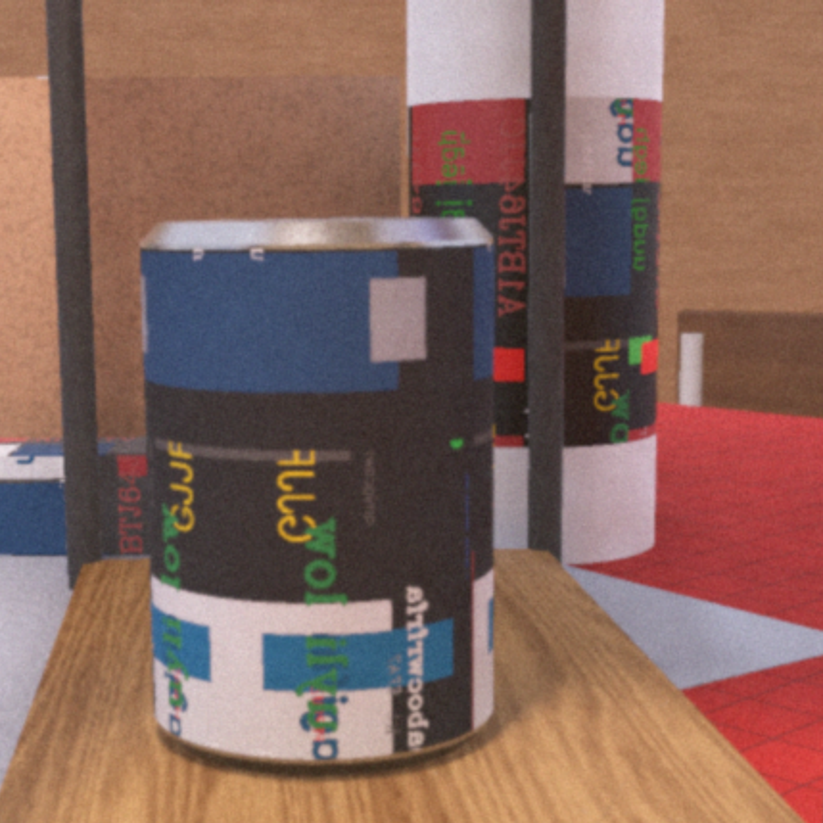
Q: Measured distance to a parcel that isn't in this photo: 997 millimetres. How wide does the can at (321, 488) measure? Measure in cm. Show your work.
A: Distance from the camera ≈ 34.0 cm
Opposite edges: (148, 496), (492, 496)
Size in pixels = 492 - 148 = 344 px
Focal length ≈ 1650 px
Real size = distance from the camera × size in pixels / focal length = 34.0 × 344 / 1650 = 7.1 cm
